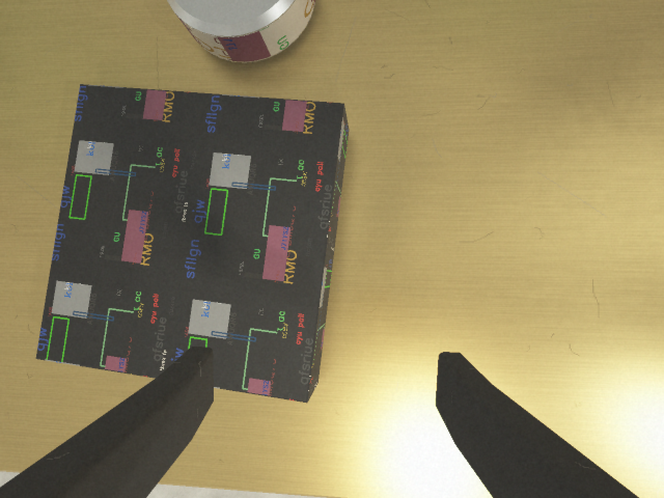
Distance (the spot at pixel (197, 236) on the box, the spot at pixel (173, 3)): 13.1 cm
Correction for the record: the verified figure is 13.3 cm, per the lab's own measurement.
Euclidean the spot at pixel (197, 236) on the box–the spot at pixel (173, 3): 13.3 cm
